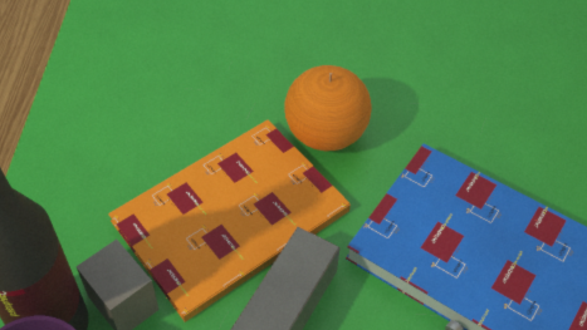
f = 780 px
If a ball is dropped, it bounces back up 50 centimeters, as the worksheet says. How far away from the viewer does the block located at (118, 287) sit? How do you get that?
Actual size ≈ 6.7 cm
Endpoints: (94, 254), (144, 320)
Size in pixels = √((144 - 94)² + (320 - 254)²) = 83 px
Depth = focal length × actual size / size in pixels = 780 × 6.7 / 83 = 63.0 cm
